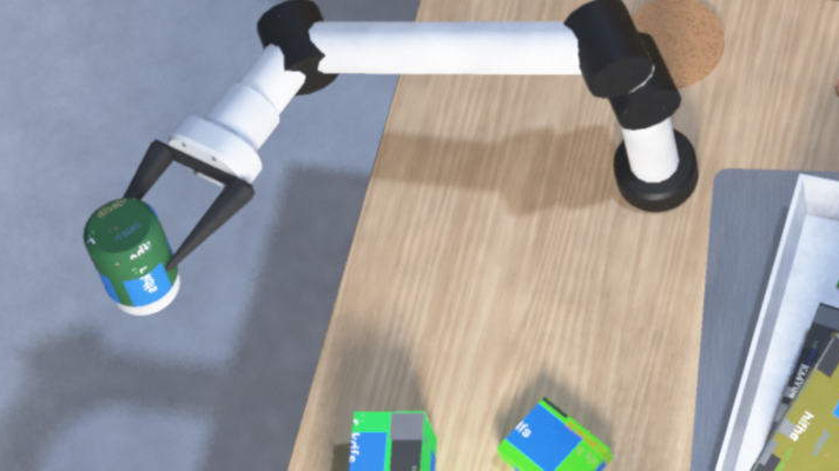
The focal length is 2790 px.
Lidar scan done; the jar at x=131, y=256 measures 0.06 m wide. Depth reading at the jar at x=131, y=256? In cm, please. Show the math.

Actual size ≈ 6.0 cm (your figure)
Edge pixels: (98, 272), (167, 240)
Size in the image = √((167 − 98)² + (272 − 240)²) = 76 px
Distance from the camera = focal length × actual size ÷ size in the image = 2790 × 6.0 ÷ 76 = 220.3 cm
